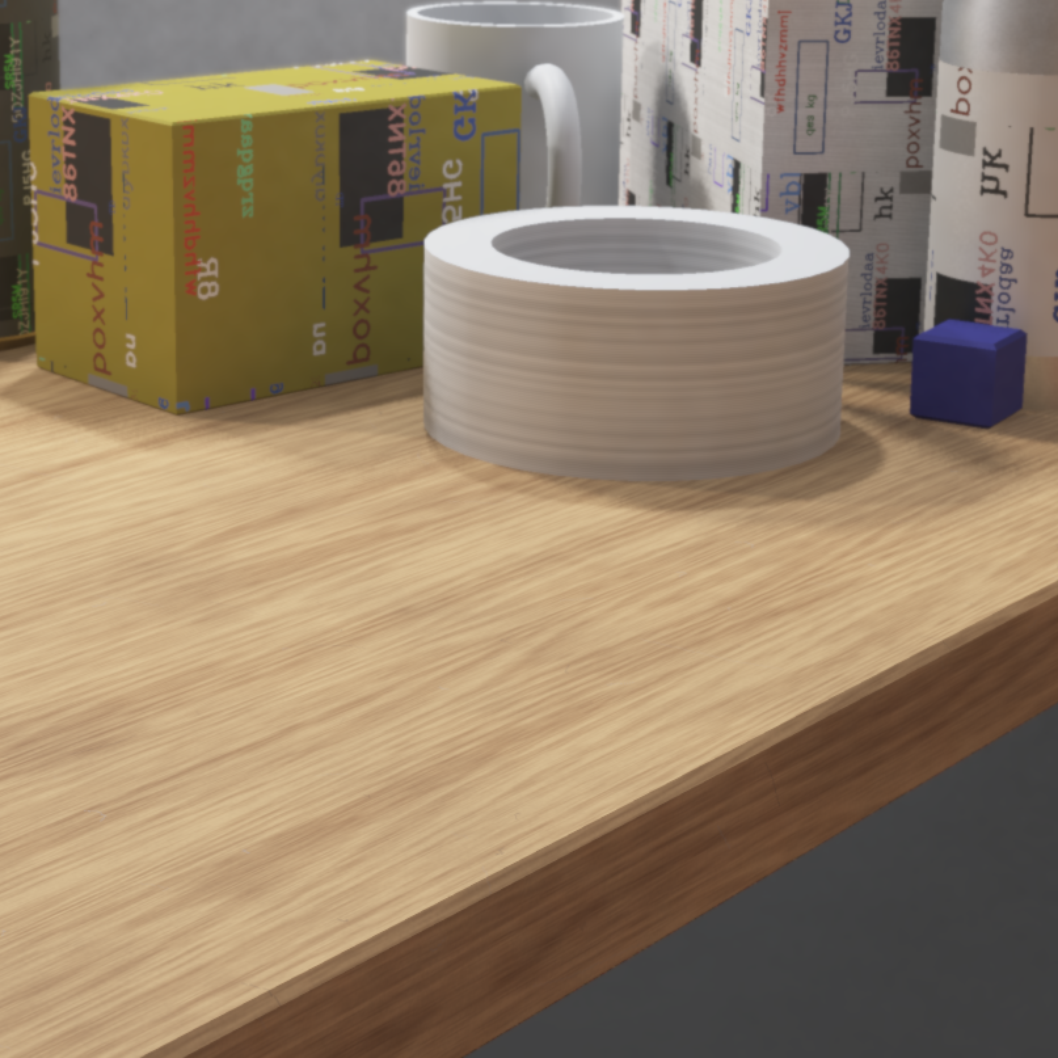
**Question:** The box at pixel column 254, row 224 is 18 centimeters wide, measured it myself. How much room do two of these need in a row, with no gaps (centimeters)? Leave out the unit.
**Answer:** 36

